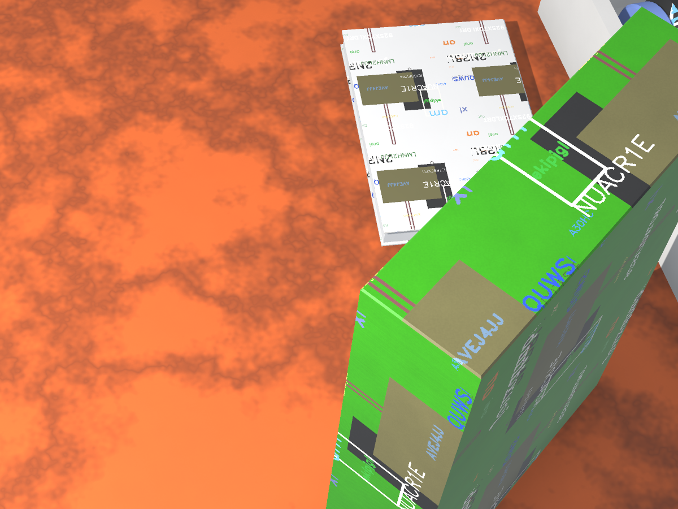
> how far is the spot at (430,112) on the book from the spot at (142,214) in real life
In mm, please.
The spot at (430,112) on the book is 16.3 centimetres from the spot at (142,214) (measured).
163
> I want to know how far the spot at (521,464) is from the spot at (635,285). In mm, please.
99
